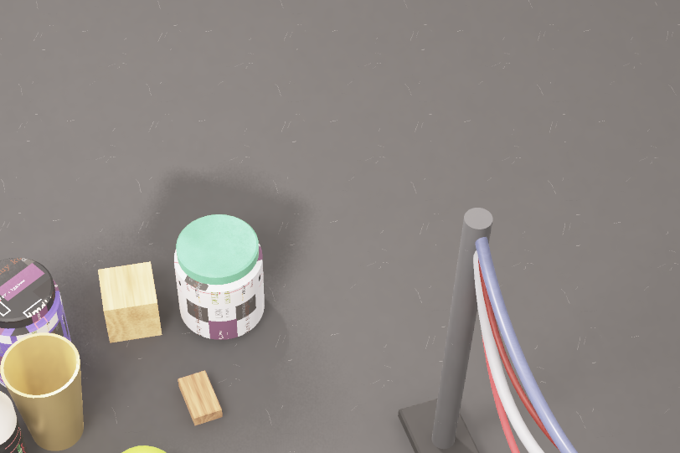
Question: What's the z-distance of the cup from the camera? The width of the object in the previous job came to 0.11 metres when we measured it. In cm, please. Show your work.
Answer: True size ≈ 6.7 cm
Opposite edges: (16, 407), (81, 375)
Apparent size = sqrt((81 - 16)^2 + (407 - 375)^2) = 72 px
Focal length ≈ 1370 px
Distance from the camera = focal length * true size / apparent size = 1370 * 6.7 / 72 = 127.5 cm
